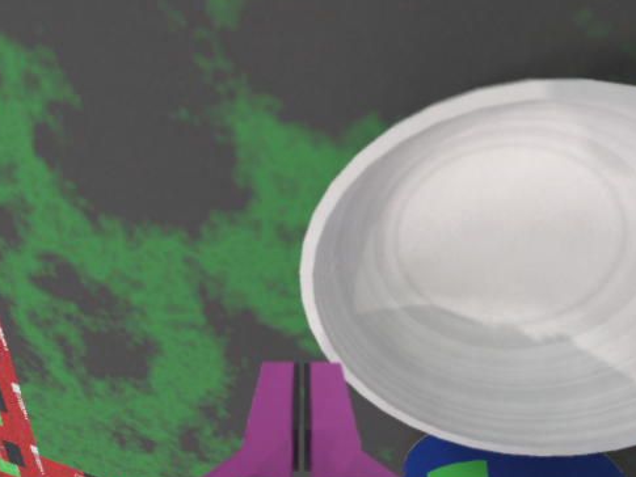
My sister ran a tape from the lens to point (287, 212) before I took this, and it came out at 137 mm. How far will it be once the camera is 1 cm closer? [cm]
12.7 cm.

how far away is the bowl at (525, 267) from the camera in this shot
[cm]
12.5 cm.

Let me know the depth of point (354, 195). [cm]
10.9 cm.

